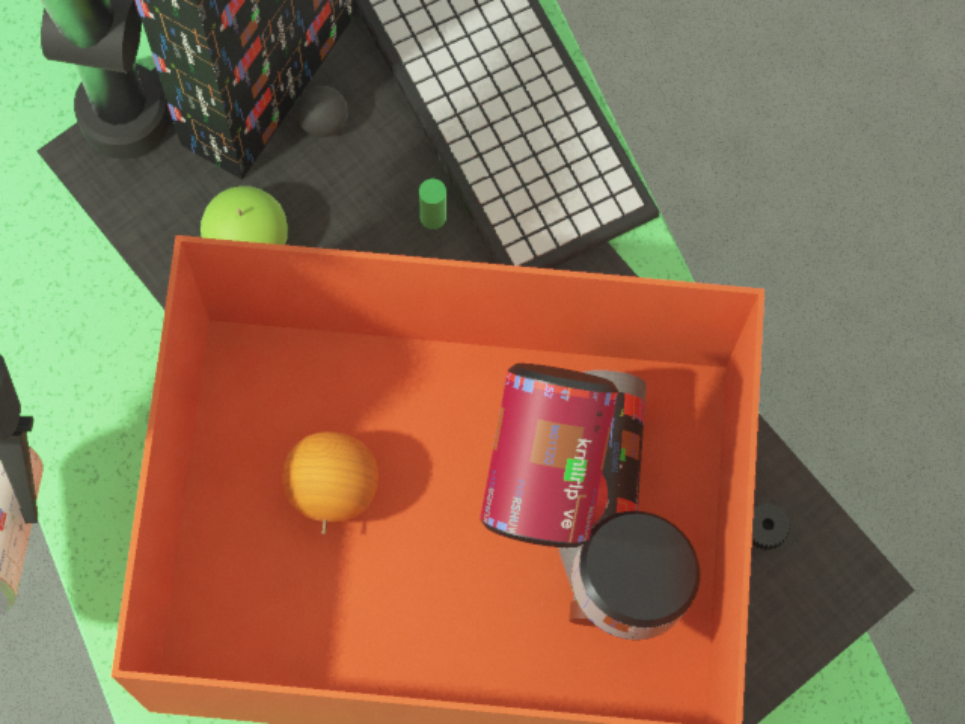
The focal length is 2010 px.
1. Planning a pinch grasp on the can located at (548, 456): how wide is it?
Probably around 0.07 m.
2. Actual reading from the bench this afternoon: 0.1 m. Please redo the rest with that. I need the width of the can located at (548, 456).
0.1 m
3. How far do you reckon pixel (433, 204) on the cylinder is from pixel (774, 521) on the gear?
Straight line: 0.47 m.
